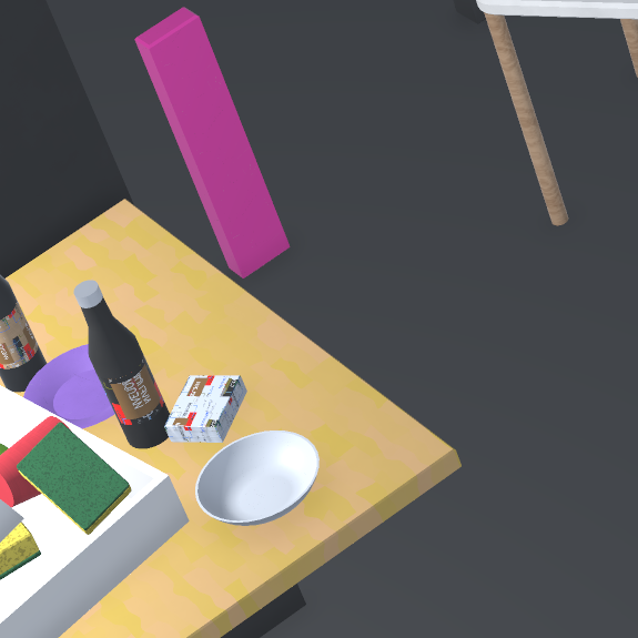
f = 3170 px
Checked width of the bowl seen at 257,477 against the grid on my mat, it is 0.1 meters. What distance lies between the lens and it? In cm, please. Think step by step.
Physical size = 10.0 cm (your figure)
Edge pixels: (201, 507), (315, 450)
Size in the image = sqrt((315 - 201)^2 + (507 - 450)^2) = 127 px
Distance from the camera = focal length * physical size / size in the image = 3170 * 10.0 / 127 = 249.6 cm
